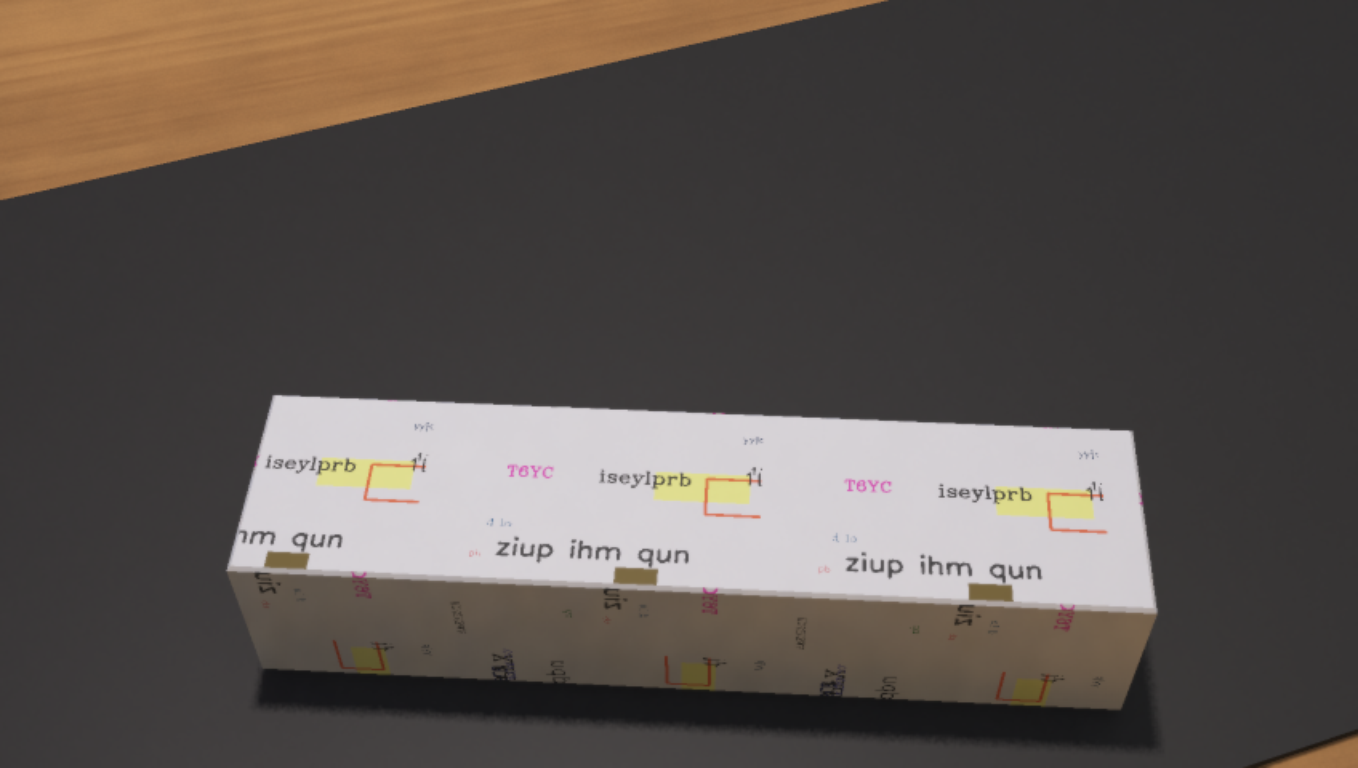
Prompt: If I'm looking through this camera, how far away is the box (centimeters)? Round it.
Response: 36 centimeters

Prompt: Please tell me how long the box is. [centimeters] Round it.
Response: 19 centimeters

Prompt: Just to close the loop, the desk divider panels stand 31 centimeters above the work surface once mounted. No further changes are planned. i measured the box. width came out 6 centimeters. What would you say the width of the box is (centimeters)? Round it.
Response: 6 centimeters

